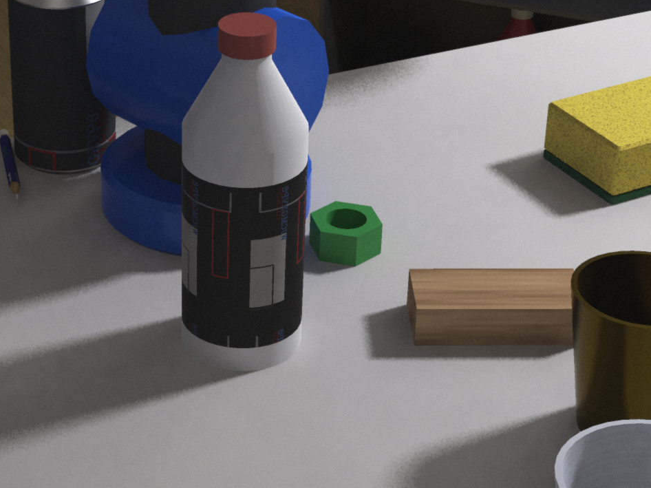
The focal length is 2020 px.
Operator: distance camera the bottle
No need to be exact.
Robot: About 105 cm
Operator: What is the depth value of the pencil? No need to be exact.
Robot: About 129 cm
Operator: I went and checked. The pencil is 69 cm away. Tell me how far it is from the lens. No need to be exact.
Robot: 69 cm
